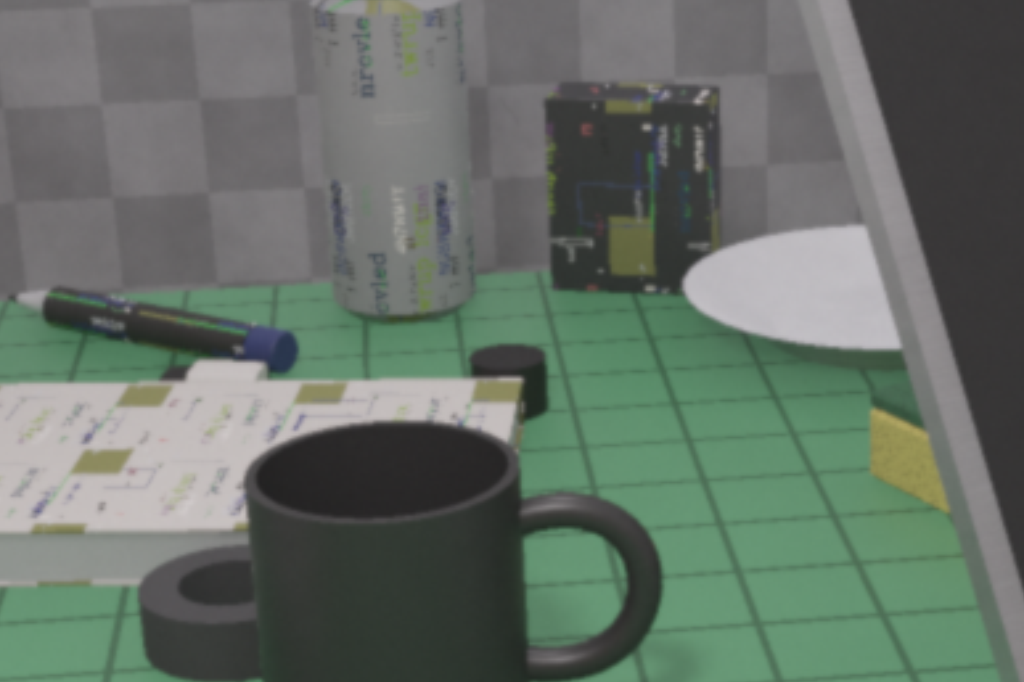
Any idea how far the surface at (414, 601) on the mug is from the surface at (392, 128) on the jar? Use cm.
38.1 centimetres
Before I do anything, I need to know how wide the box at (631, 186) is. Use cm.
7.2 centimetres
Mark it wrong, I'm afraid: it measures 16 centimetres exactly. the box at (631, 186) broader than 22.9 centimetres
no
